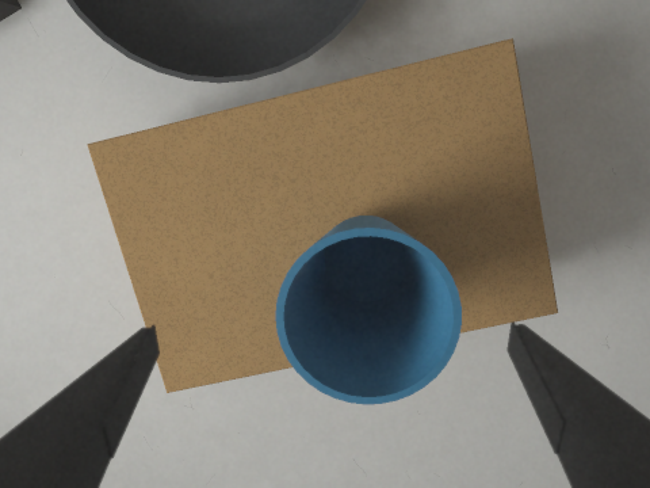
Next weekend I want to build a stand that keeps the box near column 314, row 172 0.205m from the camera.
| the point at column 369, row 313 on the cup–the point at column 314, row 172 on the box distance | 0.074m. |
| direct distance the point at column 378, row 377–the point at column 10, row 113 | 0.291m. |
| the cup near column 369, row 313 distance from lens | 0.278m. |
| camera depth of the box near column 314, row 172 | 0.283m. |
